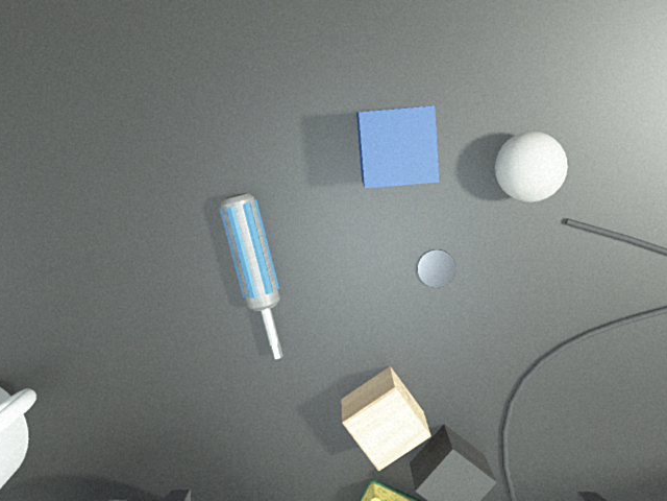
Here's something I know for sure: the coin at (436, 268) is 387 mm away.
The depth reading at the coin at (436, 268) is 387 mm.
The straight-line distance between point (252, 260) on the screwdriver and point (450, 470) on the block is 153 mm.
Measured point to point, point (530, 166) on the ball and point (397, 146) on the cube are 66 mm apart.
